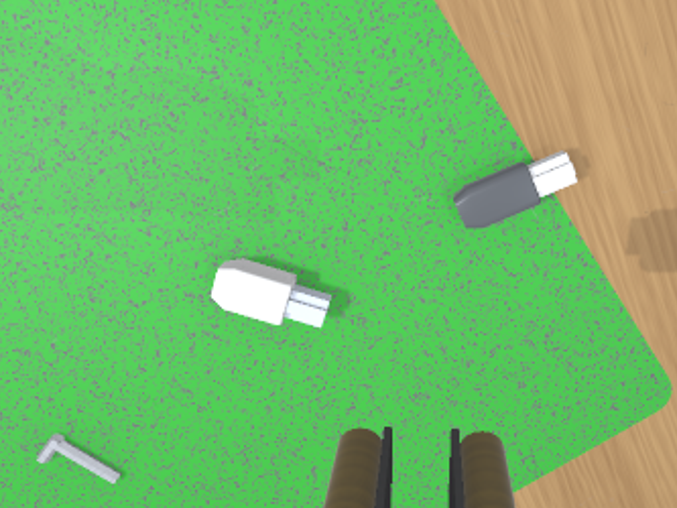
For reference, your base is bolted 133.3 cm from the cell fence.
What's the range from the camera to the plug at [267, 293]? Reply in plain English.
I'd estimate 22.8 cm.
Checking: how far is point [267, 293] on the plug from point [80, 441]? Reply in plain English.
Somewhere around 11.5 cm.
